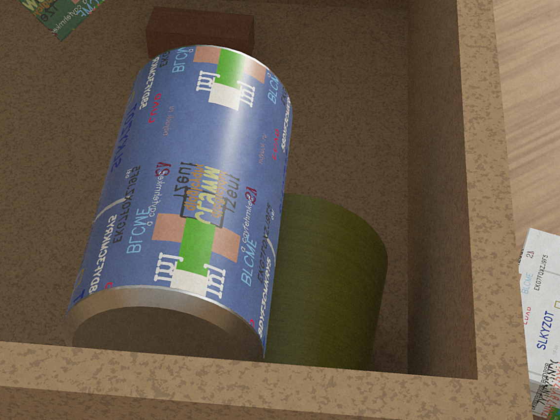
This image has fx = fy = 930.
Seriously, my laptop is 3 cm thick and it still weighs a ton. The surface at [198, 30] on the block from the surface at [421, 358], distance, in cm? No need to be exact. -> ~27 cm
